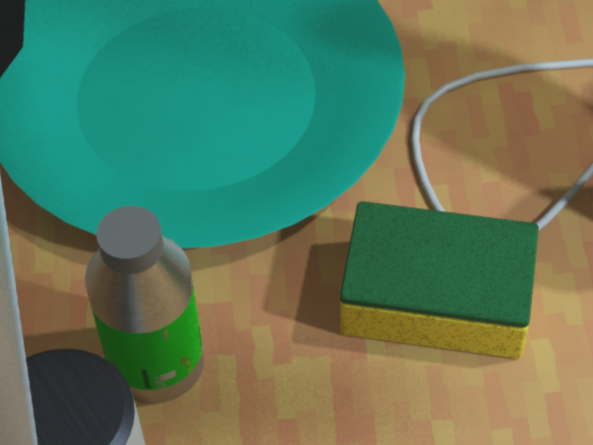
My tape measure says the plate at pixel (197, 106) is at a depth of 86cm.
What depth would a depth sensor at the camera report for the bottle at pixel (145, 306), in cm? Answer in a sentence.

The bottle at pixel (145, 306) is at a depth of 67.7cm.

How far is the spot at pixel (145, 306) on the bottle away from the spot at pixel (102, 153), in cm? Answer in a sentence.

From the spot at pixel (145, 306) on the bottle to the spot at pixel (102, 153) it is 18.7cm.

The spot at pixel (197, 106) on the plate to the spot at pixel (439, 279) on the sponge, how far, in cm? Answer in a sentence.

Measured point to point, the spot at pixel (197, 106) on the plate and the spot at pixel (439, 279) on the sponge are 20.4cm apart.

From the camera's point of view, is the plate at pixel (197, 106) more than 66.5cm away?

Yes

